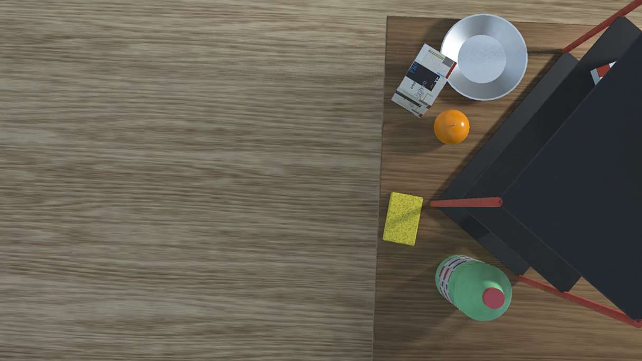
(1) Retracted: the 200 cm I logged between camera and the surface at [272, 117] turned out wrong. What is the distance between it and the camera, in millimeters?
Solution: ~2085 millimetres
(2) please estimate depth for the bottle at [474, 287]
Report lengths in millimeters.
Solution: ~1154 millimetres
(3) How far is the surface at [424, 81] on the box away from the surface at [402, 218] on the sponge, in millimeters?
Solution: ~272 millimetres
